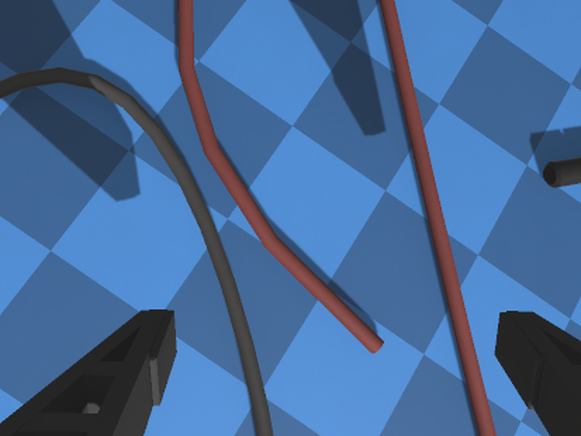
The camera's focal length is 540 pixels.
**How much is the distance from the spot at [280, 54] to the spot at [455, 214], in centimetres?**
6.5 cm.

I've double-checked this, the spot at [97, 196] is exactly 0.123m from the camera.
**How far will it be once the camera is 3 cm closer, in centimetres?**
9.3 cm.

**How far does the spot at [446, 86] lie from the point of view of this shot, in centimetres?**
14.3 cm.

